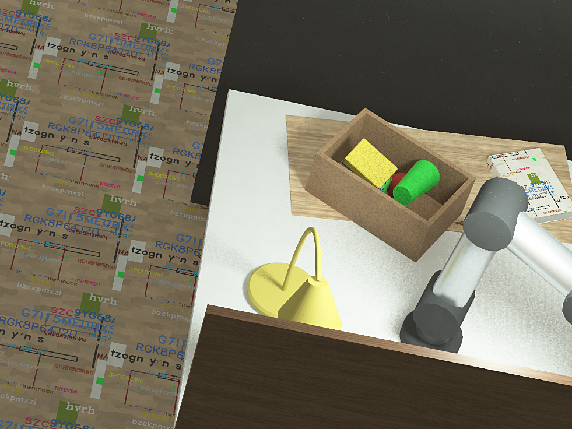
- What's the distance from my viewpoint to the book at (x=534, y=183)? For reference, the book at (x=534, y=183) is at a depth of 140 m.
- It looks closer to 4.3 m, so I'd double-check that 140 m.
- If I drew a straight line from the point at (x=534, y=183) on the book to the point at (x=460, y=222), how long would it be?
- 0.23 m
